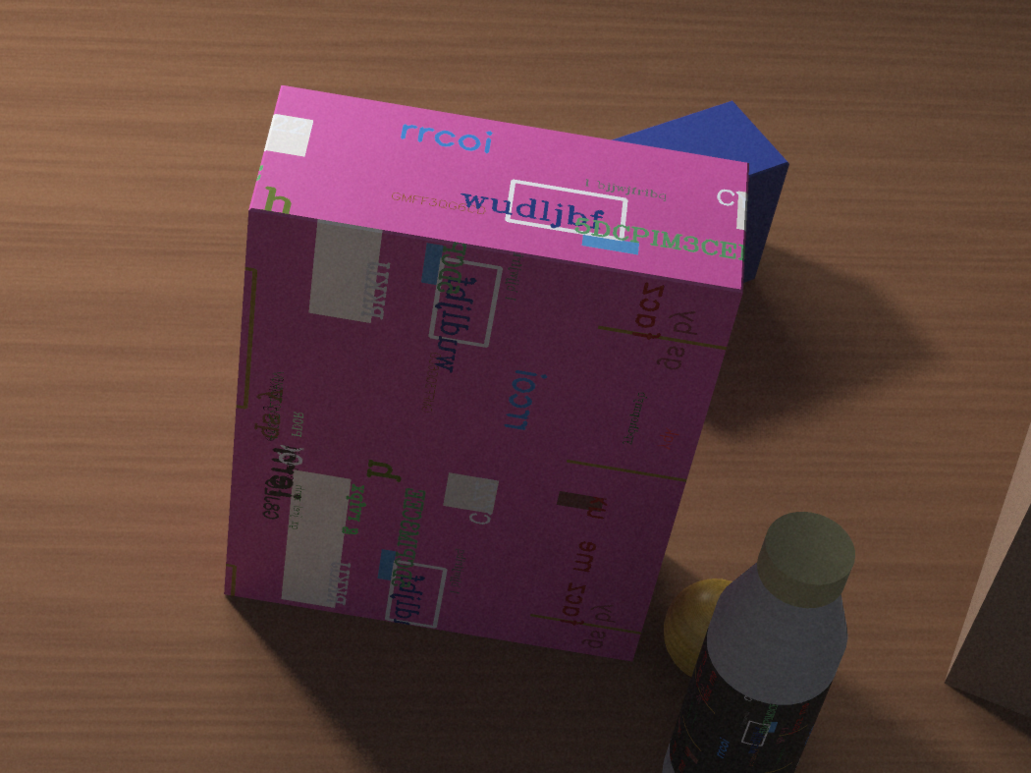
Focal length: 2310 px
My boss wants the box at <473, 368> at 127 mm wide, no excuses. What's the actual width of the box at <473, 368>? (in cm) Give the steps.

Depth ≈ 78.2 cm
Opposite edges: (240, 337), (705, 415)
Apparent span = √((705 − 240)² + (415 − 337)²) = 471 px
Physical span = depth × apparent span / focal length = 78.2 × 471 / 2310 = 15.9 cm
